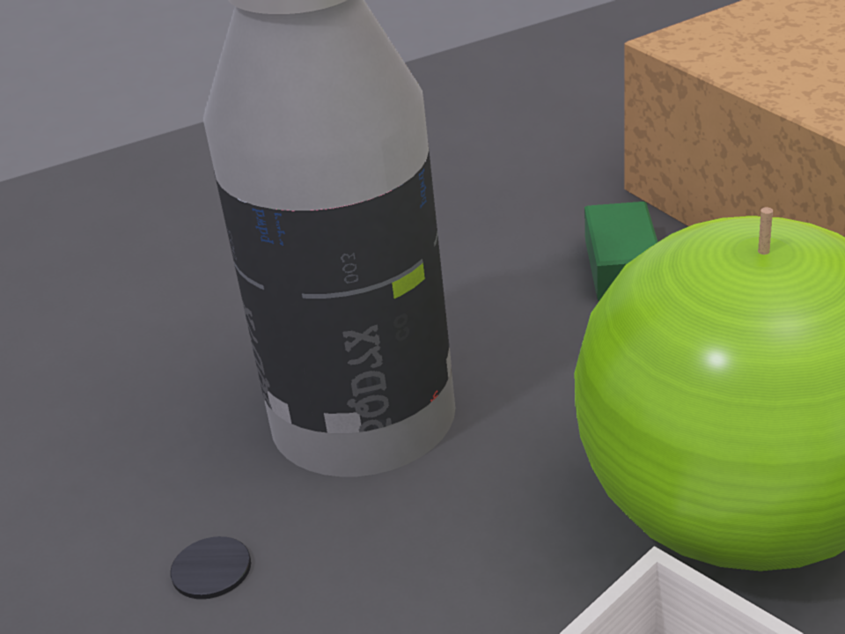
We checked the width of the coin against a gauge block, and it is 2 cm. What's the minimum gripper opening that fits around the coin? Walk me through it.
Physical size ≈ 2.0 cm, as given
There's nothing to calculate: the width is 2.0 cm.
